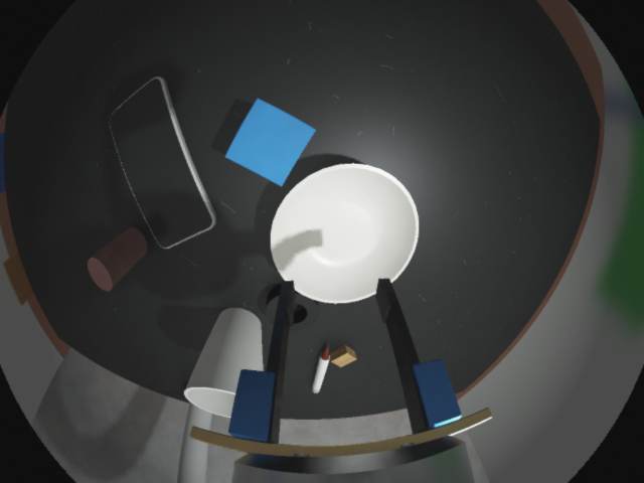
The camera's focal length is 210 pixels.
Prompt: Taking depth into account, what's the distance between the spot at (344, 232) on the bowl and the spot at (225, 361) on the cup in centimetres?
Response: 16

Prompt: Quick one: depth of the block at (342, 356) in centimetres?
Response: 27

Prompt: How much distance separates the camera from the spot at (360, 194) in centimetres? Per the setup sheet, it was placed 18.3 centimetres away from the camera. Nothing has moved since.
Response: 18.3

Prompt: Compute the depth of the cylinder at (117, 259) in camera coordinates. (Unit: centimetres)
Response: 13.1

